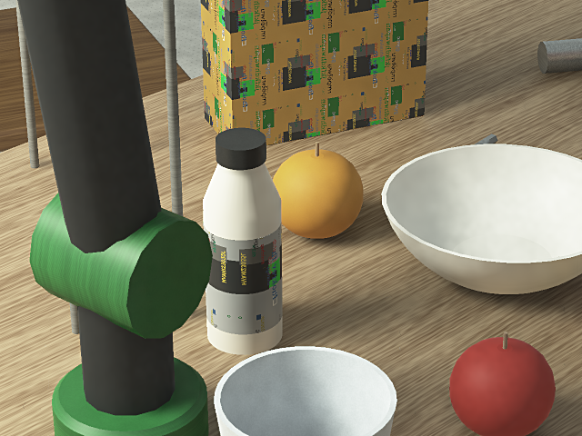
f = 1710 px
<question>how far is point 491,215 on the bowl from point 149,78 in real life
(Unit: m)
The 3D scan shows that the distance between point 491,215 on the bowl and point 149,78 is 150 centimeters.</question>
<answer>1.5 metres</answer>
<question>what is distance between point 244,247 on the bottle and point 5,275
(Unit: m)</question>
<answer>0.245 metres</answer>
